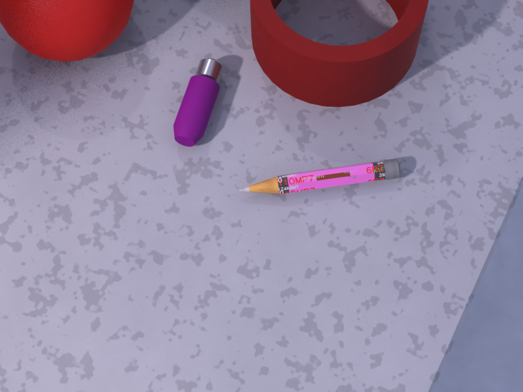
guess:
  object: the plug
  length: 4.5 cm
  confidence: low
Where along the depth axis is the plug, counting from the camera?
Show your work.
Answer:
Real span ~ 5.2 cm
Opposite edges: (183, 145), (214, 58)
Apparent span = sqrt((214 - 183)**2 + (145 - 58)**2) = 92 px
Focal length ~ 1000 px
Distance = focal length * real span / apparent span = 1000 * 5.2 / 92 = 56.5 cm
